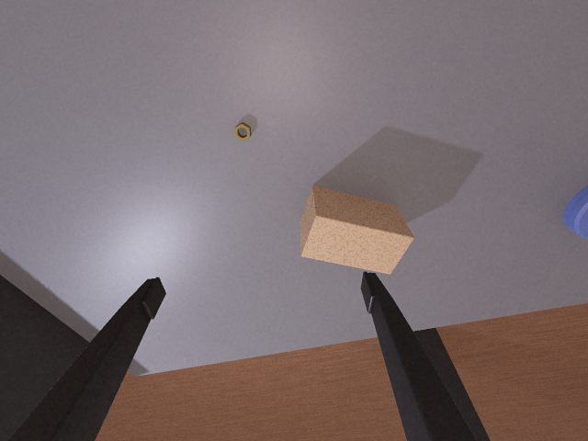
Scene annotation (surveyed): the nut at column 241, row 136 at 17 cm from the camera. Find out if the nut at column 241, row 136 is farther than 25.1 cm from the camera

No.

